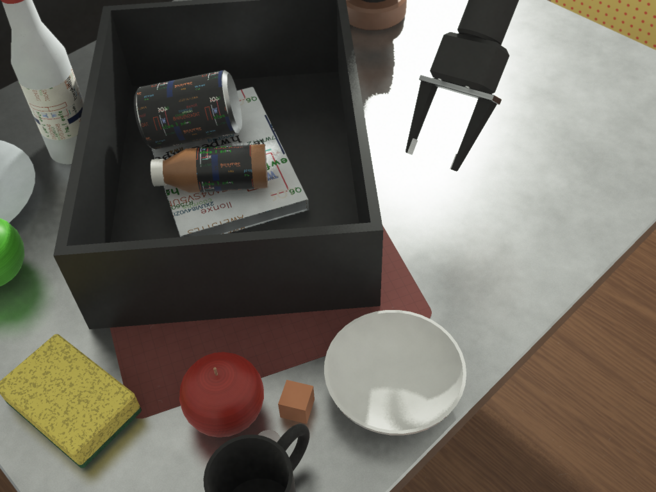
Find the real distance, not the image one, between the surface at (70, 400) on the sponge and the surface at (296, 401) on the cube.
~8.1 inches

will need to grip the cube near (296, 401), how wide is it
~1.2 inches

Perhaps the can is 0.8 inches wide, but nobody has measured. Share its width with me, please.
~2.8 inches

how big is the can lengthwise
~4.7 inches

